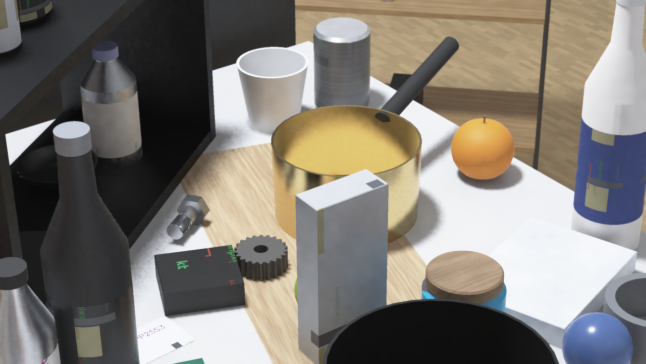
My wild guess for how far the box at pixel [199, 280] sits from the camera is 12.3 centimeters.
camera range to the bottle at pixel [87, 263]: 116.5 centimeters
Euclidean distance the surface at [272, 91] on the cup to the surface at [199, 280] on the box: 37.1 centimeters
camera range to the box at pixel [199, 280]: 143.2 centimeters
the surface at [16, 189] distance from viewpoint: 161.9 centimeters
